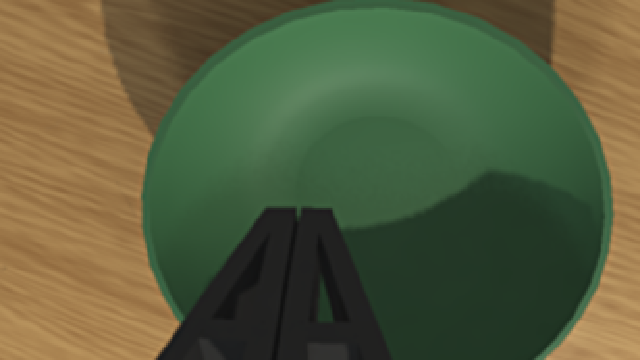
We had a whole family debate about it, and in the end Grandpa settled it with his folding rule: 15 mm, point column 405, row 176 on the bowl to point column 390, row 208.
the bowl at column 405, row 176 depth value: 238 mm.
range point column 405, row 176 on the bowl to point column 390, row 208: 15 mm.
